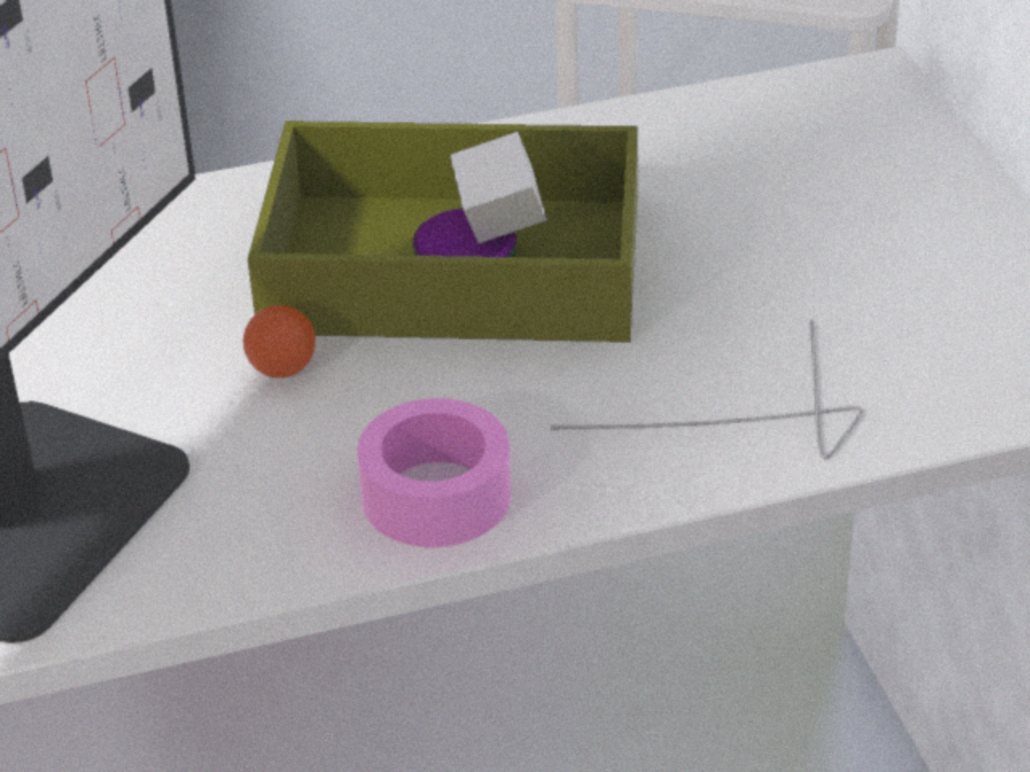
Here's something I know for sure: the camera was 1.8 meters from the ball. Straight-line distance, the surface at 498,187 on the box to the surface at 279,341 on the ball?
0.23 meters
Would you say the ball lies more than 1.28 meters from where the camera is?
Yes
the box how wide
0.06 meters
